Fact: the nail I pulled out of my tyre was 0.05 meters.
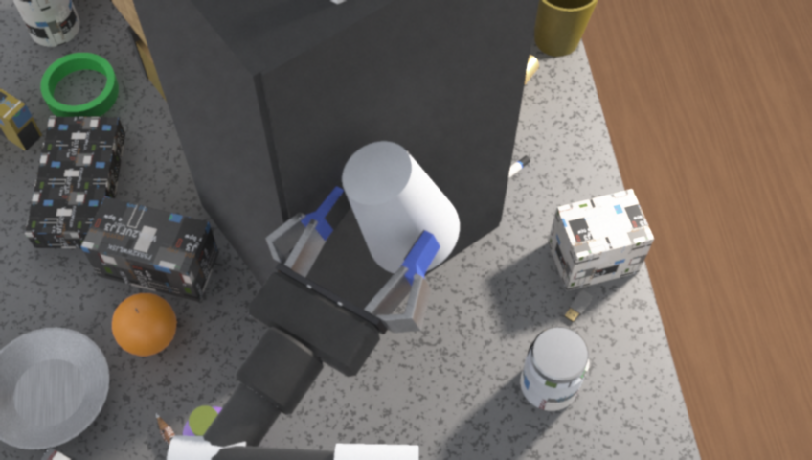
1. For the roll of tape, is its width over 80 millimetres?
yes
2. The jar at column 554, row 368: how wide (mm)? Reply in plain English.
Edge to edge, the jar at column 554, row 368 spans 63 millimetres.
